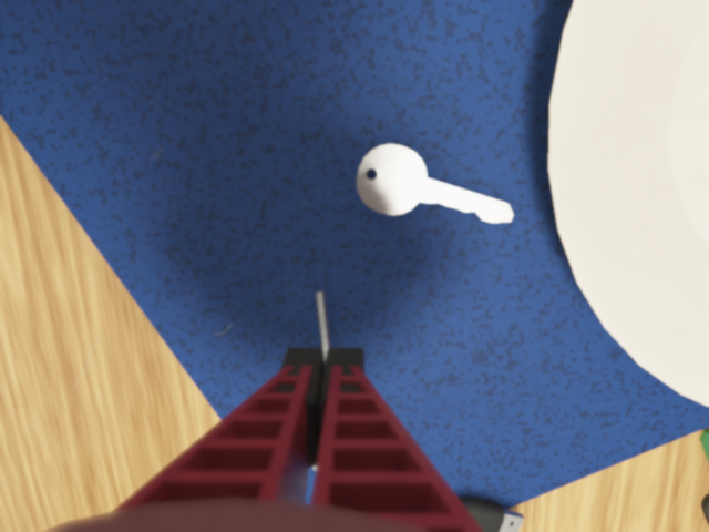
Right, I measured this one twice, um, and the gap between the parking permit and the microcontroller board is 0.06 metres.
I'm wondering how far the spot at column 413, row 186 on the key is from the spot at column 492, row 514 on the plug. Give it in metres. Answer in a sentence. The spot at column 492, row 514 on the plug and the spot at column 413, row 186 on the key are 0.14 metres apart.
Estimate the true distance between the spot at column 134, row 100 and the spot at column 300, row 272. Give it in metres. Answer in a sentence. The distance from the spot at column 134, row 100 to the spot at column 300, row 272 is 0.08 metres.
